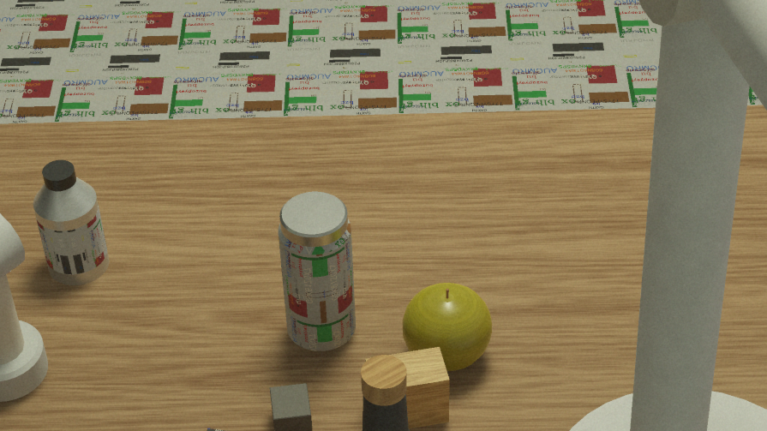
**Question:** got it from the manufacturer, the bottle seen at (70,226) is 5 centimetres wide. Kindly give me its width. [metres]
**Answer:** You said it's 0.05 m.

